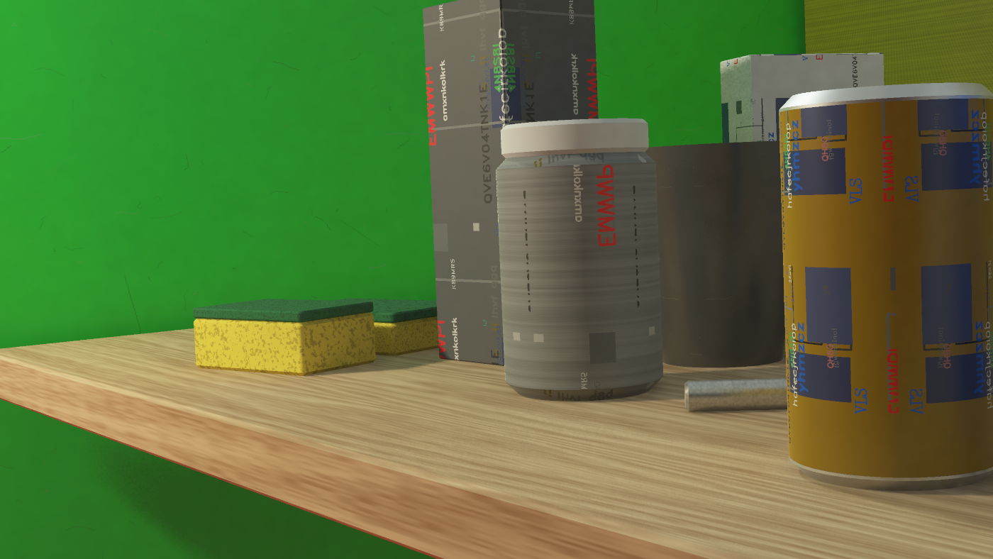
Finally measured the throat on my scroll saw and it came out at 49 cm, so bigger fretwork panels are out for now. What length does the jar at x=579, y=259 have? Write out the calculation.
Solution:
Depth ≈ 57.3 cm
Edges: (573, 120), (585, 400)
Size in the image = √((585 − 573)² + (400 − 120)²) = 280 px
Focal length ≈ 1300 px
Actual size = depth × size in the image / focal length = 57.3 × 280 / 1300 = 12.3 cm
